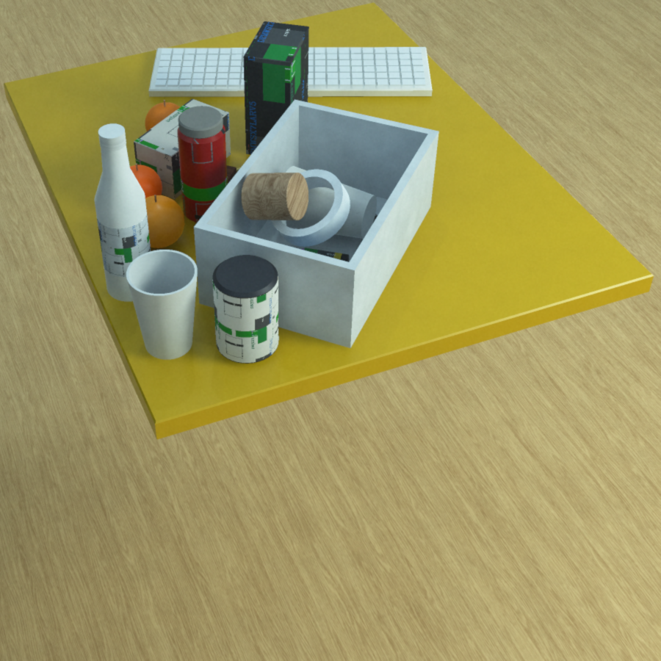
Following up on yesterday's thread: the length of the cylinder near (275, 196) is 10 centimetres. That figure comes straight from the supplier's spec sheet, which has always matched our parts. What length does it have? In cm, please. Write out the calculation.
Physical span = 10.0 cm (as stated)
Answer: 10.0 cm
